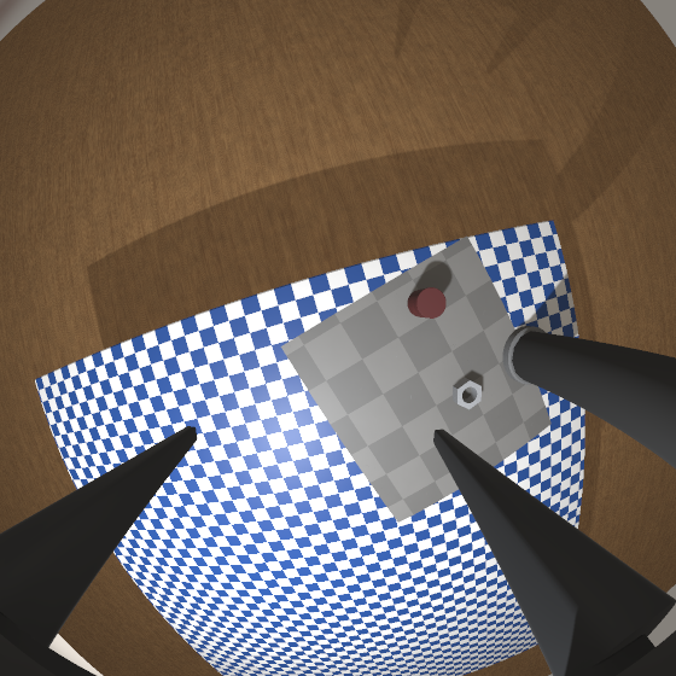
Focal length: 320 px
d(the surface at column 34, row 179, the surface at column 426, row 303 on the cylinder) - 2.243 m
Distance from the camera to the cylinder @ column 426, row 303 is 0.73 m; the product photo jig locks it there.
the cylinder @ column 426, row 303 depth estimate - 0.73 m
